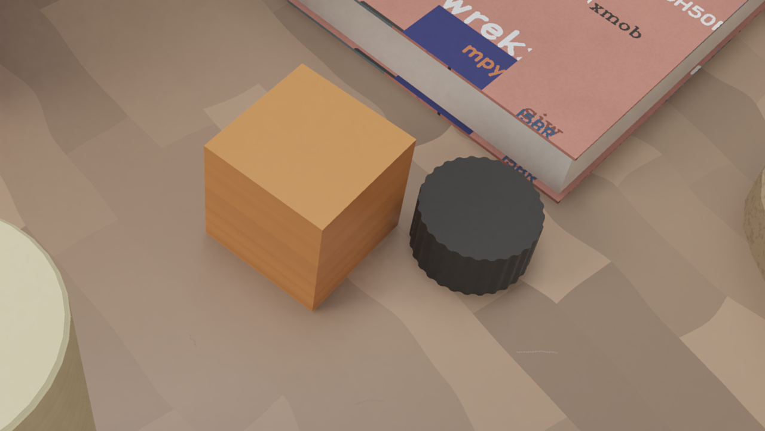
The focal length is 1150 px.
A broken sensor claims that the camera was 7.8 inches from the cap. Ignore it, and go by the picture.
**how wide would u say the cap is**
I'd put it at 1.2 inches.

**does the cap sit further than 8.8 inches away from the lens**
Yes

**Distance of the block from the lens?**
Roughly 9.8 inches.

